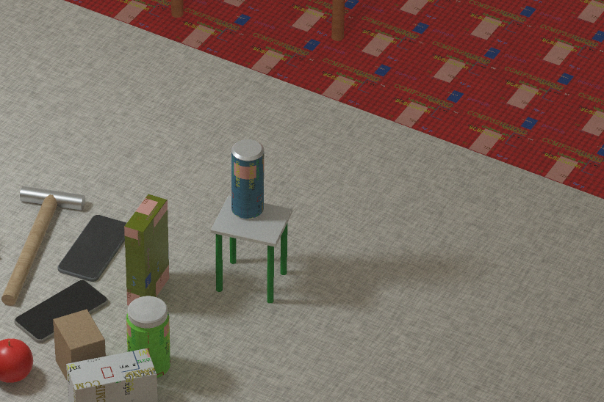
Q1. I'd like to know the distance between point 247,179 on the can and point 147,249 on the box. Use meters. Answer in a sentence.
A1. Between point 247,179 on the can and point 147,249 on the box, the distance is 0.2 metres.

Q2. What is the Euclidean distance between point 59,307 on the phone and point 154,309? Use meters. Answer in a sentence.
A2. The distance from point 59,307 on the phone to point 154,309 is 0.24 metres.

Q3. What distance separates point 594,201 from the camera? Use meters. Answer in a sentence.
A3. Point 594,201 sits 4.66 metres from the camera.

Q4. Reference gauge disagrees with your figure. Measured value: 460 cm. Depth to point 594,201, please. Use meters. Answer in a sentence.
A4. Seen from the camera, point 594,201 lies at a depth of 4.6 metres.

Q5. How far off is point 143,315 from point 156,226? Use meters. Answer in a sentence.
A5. A straight line from point 156,226 to point 143,315 would be 0.19 metres long.

